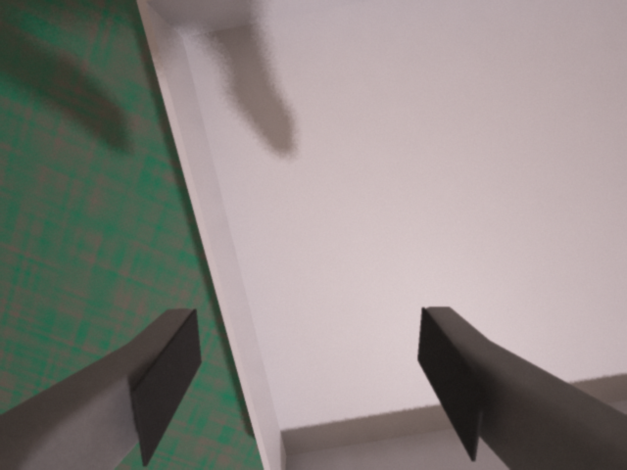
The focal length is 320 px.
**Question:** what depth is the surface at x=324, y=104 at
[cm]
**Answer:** 15.3 cm

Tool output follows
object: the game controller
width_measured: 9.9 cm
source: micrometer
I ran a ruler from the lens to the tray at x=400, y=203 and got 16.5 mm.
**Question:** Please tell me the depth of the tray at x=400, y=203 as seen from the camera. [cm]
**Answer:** Roughly 16.5 cm. The 16.5 mm figure must have the wrong number or unit.

